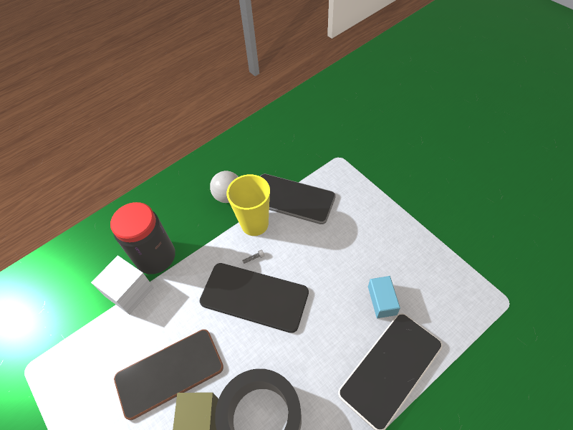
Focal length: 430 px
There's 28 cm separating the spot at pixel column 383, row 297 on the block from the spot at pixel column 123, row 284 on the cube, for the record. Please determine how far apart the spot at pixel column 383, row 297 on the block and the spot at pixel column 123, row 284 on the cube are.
28 cm
